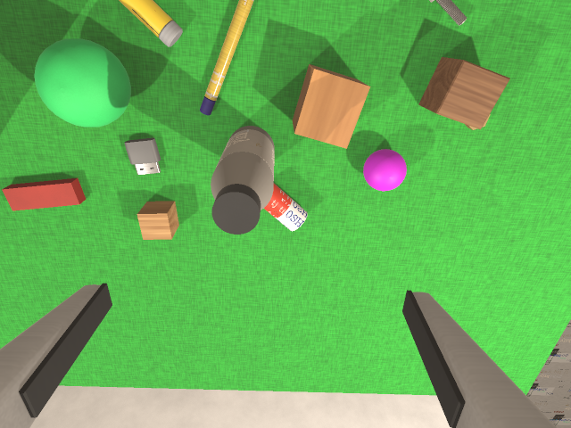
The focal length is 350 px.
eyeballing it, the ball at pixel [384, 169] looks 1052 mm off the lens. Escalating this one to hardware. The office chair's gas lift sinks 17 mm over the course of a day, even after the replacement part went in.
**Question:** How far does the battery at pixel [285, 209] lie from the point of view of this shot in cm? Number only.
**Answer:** 34.4

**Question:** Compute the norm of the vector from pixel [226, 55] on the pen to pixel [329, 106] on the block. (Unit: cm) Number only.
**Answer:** 9.9

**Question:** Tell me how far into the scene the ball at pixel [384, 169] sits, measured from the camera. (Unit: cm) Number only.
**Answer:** 31.3

